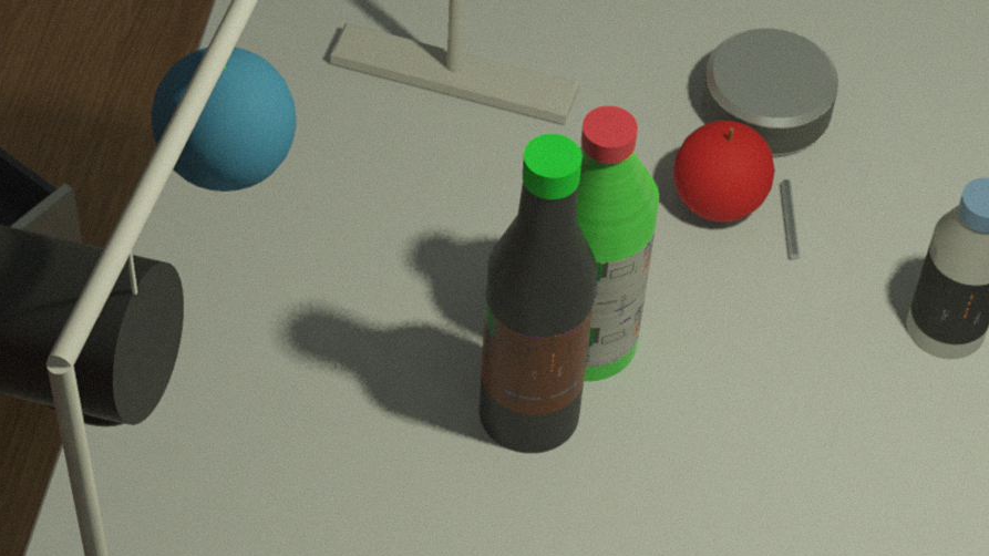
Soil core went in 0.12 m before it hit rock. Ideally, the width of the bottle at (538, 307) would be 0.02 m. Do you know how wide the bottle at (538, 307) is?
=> 0.06 m
